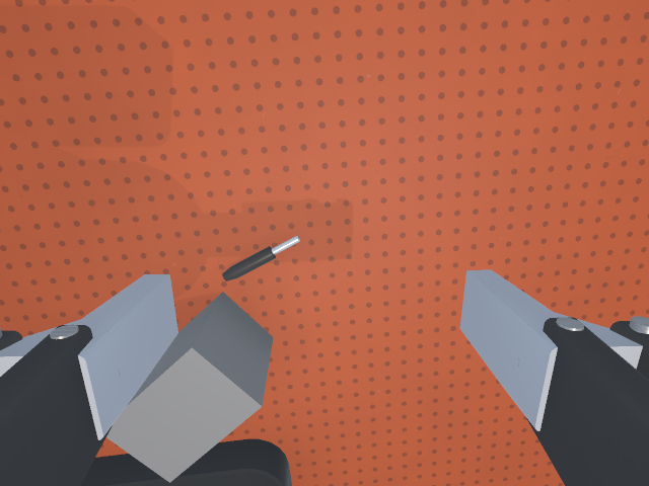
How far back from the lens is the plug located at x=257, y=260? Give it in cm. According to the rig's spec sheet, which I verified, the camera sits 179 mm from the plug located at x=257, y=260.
17.9
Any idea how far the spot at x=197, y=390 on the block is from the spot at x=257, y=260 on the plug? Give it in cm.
6.4
